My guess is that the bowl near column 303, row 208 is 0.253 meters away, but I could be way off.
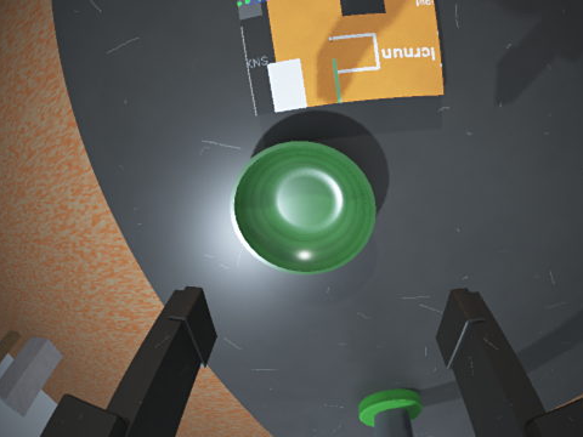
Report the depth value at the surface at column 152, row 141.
0.217 meters
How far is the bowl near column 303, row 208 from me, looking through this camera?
0.222 meters
